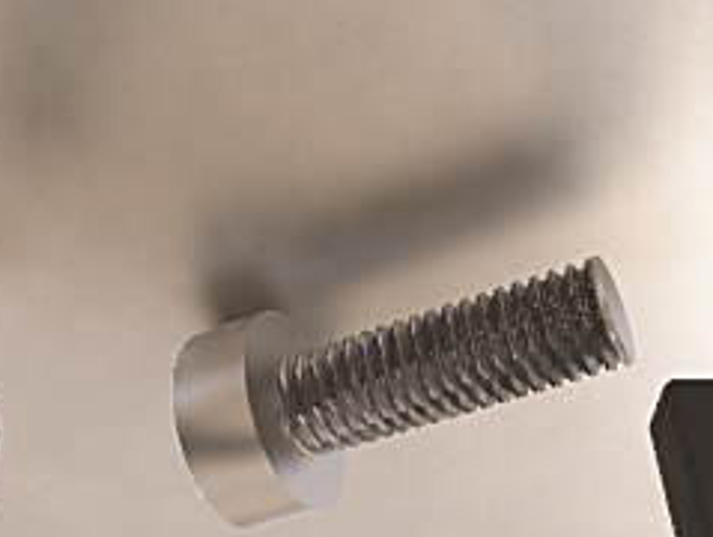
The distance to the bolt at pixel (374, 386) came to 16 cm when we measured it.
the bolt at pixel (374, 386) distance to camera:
16 cm
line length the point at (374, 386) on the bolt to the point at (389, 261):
2.1 cm
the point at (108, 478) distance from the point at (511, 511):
8.2 cm
